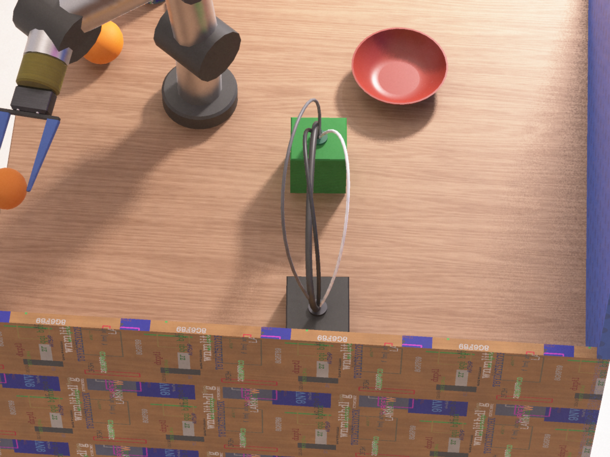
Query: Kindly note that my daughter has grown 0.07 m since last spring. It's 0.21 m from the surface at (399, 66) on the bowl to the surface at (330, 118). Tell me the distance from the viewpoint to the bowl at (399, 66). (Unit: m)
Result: 3.91 m.
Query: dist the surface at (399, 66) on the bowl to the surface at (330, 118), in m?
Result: 0.21 m.
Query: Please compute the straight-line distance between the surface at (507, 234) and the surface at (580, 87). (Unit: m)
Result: 0.3 m.
